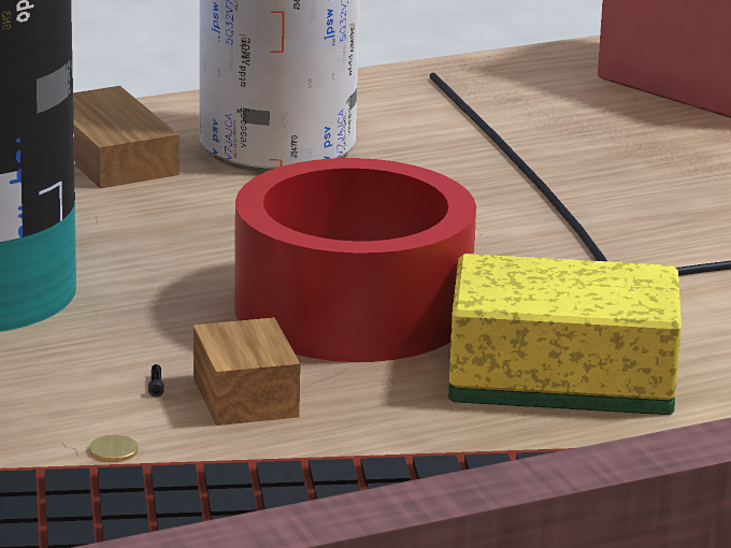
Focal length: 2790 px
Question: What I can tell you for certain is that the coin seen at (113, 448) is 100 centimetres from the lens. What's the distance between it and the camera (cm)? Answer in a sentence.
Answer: That's given as 100 centimetres.

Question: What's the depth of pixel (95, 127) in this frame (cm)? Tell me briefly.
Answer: 123.5 centimetres.

